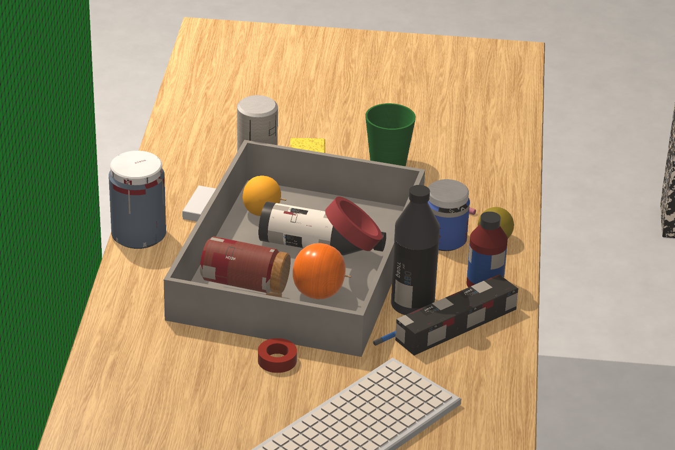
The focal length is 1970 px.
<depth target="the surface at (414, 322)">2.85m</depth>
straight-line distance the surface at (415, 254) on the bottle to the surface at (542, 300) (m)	1.39
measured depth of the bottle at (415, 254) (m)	2.86
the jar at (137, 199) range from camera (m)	2.99
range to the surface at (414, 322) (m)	2.85
